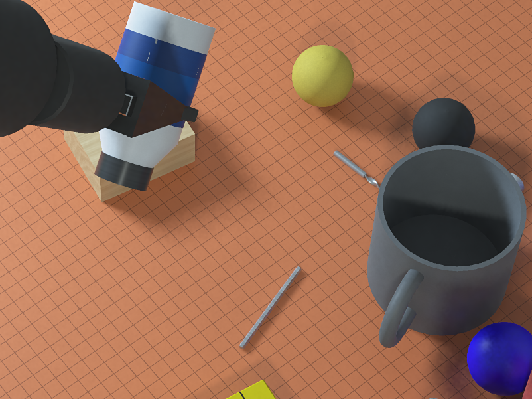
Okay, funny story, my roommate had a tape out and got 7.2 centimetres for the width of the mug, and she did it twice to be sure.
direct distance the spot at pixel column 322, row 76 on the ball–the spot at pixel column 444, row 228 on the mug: 10.7 centimetres
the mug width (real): 7.2 centimetres
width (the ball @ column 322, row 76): 3.3 centimetres
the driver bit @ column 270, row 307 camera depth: 93.5 centimetres
